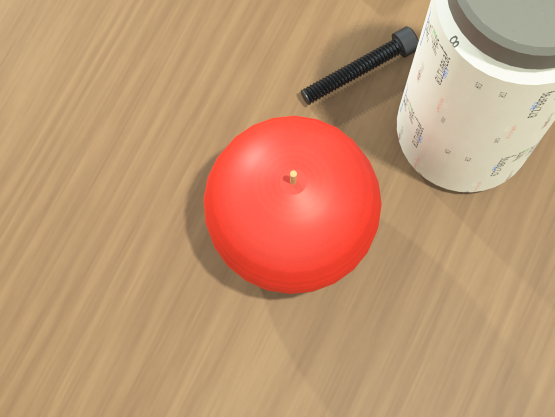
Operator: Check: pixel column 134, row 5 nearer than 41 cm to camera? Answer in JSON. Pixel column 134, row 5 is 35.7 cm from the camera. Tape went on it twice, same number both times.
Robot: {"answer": true}
